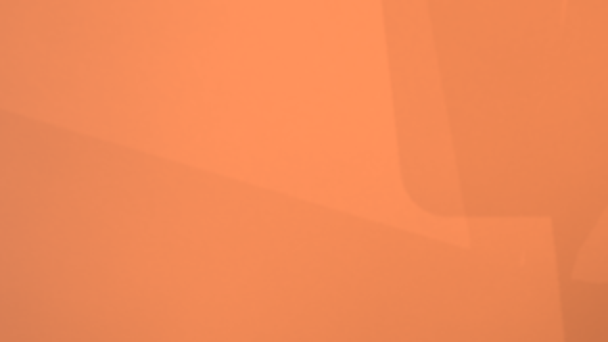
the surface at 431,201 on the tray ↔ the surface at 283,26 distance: 0.028m
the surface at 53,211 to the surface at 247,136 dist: 0.029m
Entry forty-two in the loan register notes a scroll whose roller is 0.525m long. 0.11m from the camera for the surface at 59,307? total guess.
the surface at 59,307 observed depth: 0.109m
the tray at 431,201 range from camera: 0.091m
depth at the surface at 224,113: 0.091m
